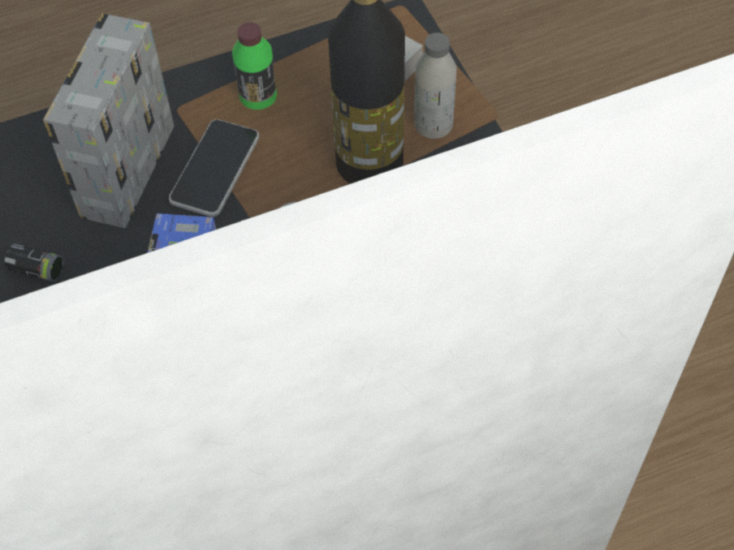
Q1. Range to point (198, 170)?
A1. About 1.56 metres from the camera.

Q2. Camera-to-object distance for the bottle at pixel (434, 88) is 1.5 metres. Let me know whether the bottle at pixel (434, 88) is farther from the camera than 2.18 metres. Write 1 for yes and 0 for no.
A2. 0

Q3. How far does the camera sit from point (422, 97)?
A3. The camera is 1.52 metres from point (422, 97).

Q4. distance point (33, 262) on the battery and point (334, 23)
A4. I get 0.46 metres.

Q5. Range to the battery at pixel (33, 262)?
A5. It's 1.45 metres away.

